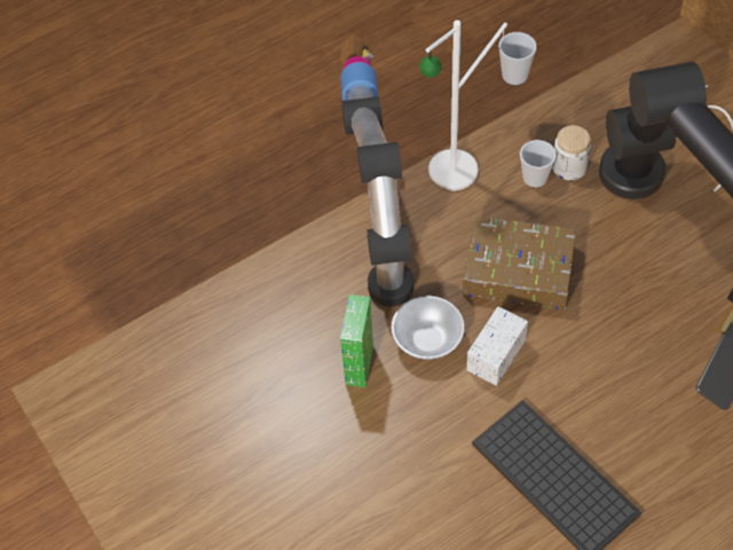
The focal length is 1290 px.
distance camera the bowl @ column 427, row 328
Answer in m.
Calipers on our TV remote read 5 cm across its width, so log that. 2.53 m.
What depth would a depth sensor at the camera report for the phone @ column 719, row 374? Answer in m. 2.26 m.
